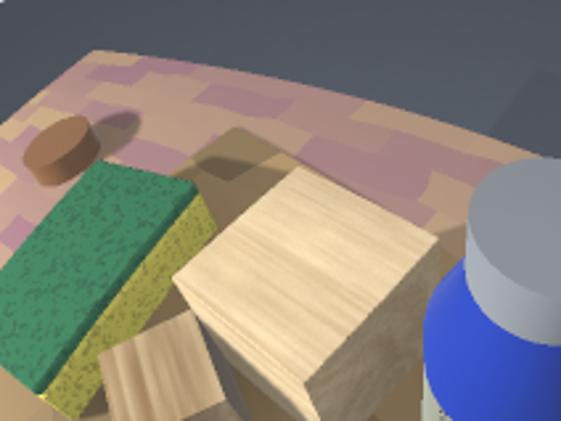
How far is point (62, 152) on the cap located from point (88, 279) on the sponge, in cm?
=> 13.9 cm
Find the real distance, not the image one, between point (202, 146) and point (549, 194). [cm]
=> 24.3 cm
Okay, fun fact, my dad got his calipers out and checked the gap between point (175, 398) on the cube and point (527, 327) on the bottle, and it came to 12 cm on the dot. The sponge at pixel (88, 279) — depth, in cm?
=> 22 cm
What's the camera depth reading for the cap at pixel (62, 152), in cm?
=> 33.6 cm
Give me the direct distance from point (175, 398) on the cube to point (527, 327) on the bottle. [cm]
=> 12 cm
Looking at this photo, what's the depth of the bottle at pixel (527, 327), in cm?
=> 7.9 cm
